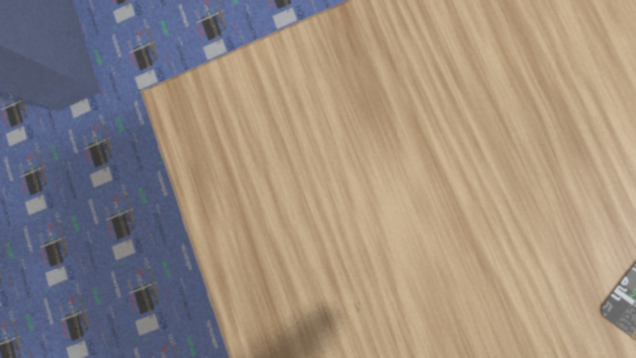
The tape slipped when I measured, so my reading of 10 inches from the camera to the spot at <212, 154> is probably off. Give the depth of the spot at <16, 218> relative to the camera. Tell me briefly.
47.3 inches or so.
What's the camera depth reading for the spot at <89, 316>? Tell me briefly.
The camera is 45.1 inches from the spot at <89, 316>.
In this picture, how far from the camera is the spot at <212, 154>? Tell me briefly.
Roughly 7.4 inches.
